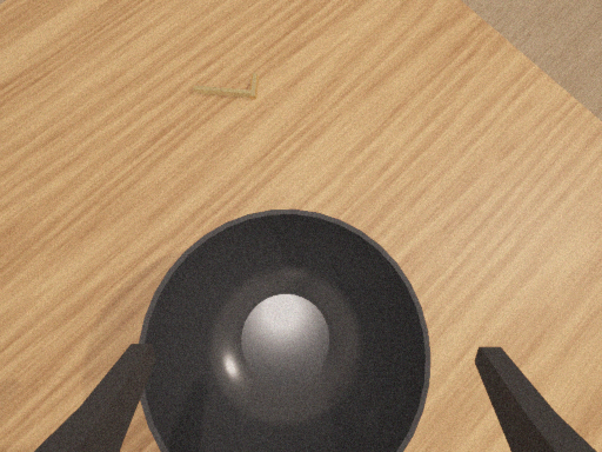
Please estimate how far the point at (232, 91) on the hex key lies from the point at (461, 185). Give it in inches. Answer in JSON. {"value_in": 7.8}
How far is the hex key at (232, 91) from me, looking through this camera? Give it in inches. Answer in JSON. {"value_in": 11.1}
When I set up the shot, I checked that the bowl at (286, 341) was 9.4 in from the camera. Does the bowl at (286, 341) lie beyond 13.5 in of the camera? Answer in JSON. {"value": false}
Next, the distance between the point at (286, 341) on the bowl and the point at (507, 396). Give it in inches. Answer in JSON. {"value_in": 6.5}
